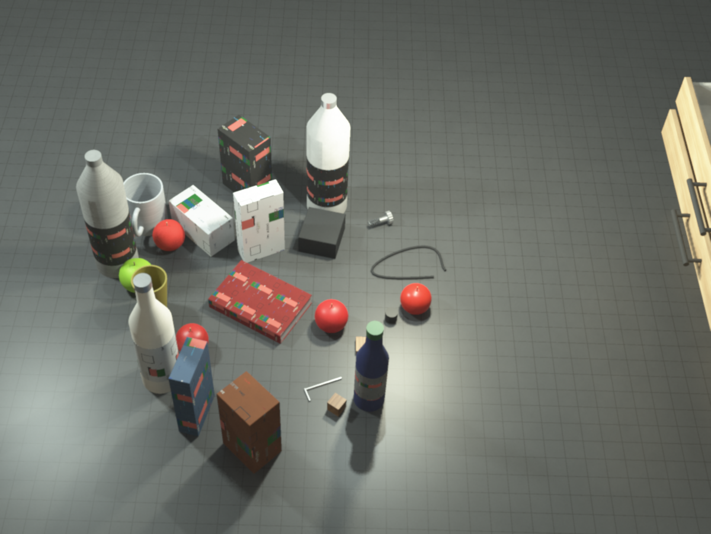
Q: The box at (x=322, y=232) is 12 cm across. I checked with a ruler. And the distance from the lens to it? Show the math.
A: Actual size = 12.0 cm (your figure)
Edge pixels: (301, 228), (342, 236)
Size in pixels = sqrt((342 - 301)^2 + (236 - 228)^2) = 42 px
Focal length ≈ 1030 px
Distance = focal length * actual size / size in pixels = 1030 * 12.0 / 42 = 294.3 cm
